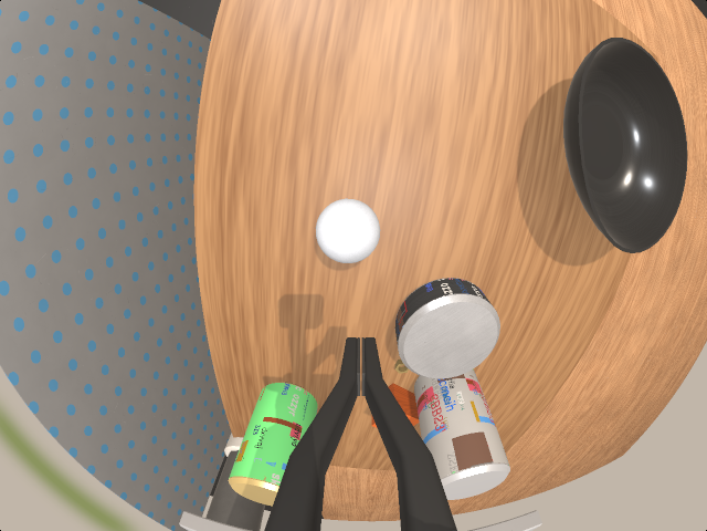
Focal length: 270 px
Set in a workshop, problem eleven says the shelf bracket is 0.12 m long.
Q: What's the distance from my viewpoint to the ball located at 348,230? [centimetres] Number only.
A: 15.8
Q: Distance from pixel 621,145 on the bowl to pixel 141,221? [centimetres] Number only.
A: 72.7
